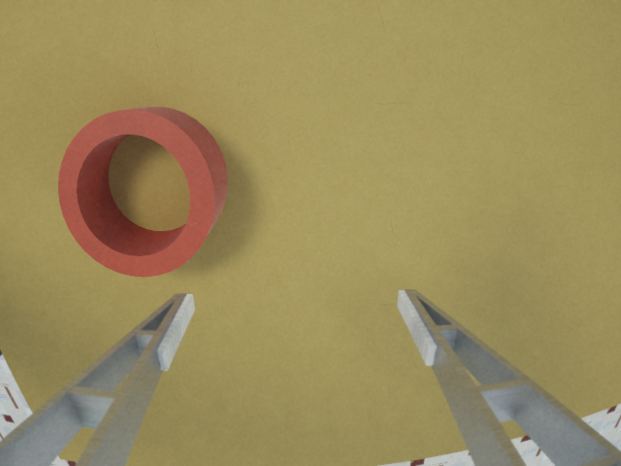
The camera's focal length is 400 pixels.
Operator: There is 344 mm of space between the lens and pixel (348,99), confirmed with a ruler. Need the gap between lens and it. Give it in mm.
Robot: 344 mm
